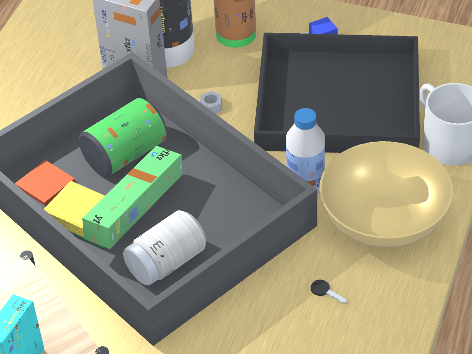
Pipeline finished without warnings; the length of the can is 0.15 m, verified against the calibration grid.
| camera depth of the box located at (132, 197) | 2.26 m |
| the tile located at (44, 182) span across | 0.07 m |
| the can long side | 0.15 m |
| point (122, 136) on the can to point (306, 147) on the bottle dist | 0.32 m |
